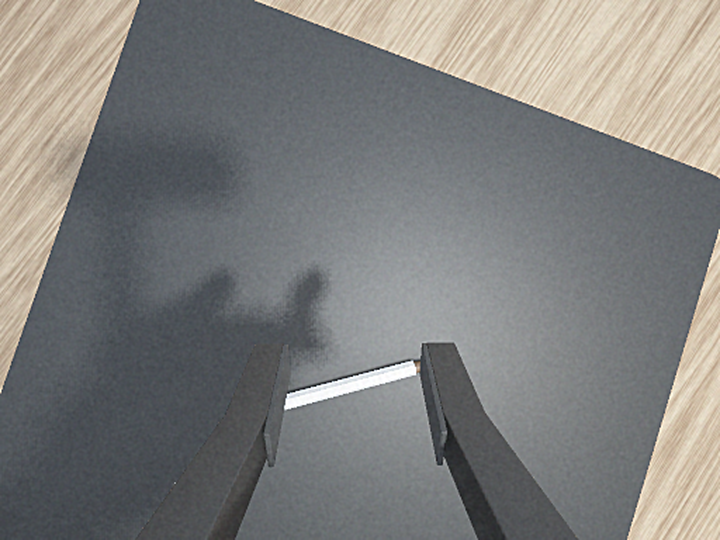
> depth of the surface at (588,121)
29.1 centimetres
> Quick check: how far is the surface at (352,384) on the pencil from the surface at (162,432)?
11.7 centimetres
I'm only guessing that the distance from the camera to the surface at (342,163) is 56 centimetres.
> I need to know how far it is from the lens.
27.4 centimetres
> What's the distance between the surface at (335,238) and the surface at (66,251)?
15.8 centimetres
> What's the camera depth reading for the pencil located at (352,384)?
26.5 centimetres
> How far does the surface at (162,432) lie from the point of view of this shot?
26.2 centimetres
